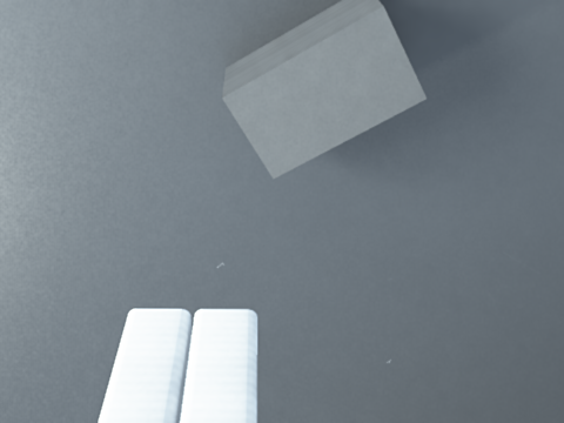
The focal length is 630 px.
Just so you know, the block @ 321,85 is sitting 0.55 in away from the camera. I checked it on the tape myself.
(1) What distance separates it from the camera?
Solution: About 8.1 in, going by the photo. Is 0.55 in a typo?
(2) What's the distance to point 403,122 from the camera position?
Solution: 9.9 in or so.
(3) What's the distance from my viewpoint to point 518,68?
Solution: 9.5 in or so.
